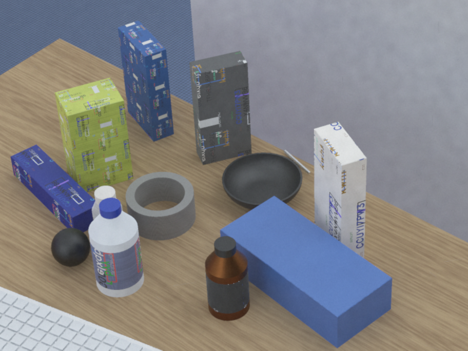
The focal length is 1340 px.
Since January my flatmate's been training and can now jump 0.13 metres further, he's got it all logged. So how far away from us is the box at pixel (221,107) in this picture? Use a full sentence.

The scene depth at the box at pixel (221,107) is 2.08 metres.

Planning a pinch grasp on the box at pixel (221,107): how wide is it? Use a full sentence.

The box at pixel (221,107) has a width of 0.09 metres.

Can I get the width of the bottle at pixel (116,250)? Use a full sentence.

The span of the bottle at pixel (116,250) from edge to edge is 0.07 metres.

